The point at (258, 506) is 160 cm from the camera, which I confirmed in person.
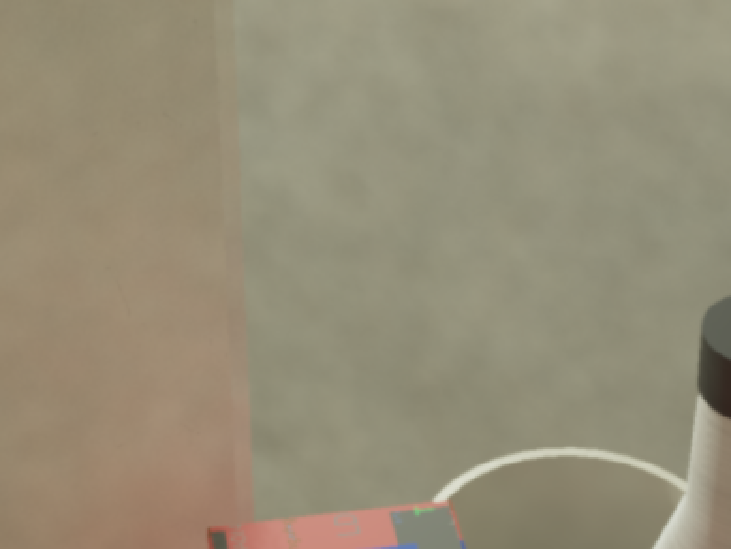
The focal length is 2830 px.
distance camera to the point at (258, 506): 160 cm
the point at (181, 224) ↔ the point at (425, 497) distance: 76.8 cm
